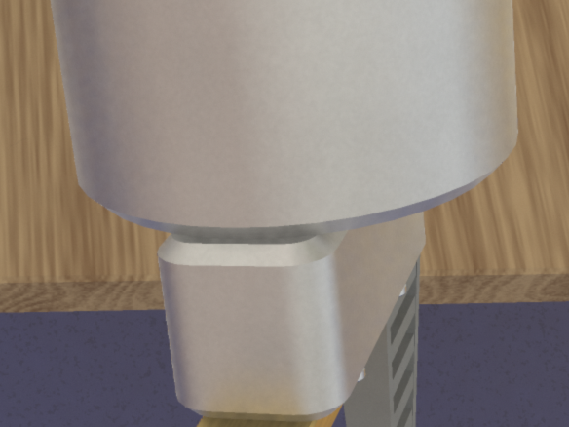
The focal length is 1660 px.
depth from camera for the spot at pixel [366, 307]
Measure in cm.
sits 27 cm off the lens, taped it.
Along the camera's viewing axis, the spot at pixel [366, 307] is 27 cm out.

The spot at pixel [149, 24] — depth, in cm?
Along the camera's viewing axis, the spot at pixel [149, 24] is 24.1 cm out.

